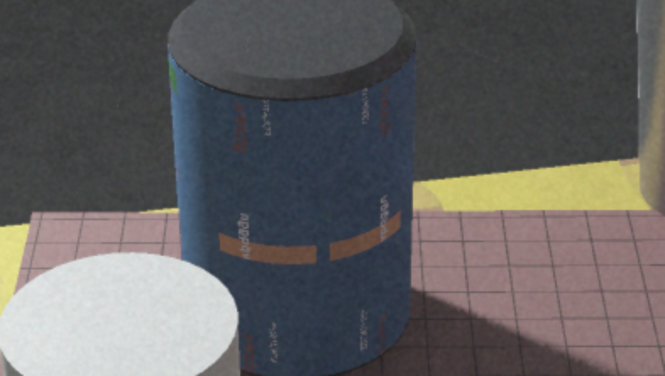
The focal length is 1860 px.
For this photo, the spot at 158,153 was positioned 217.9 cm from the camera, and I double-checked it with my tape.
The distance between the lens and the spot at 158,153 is 217.9 cm.
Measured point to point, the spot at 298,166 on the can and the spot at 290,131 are 1.3 cm apart.
